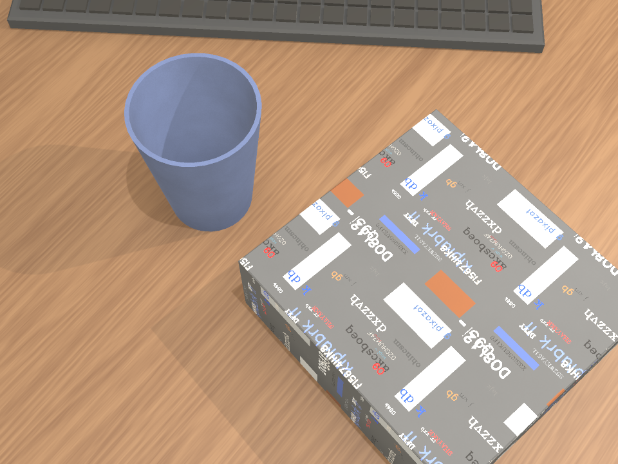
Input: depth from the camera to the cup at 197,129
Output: about 0.625 m
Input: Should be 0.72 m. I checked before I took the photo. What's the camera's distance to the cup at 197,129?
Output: 0.72 m
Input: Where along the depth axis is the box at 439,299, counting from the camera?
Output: about 0.615 m
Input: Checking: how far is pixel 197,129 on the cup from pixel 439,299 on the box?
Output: about 0.25 m
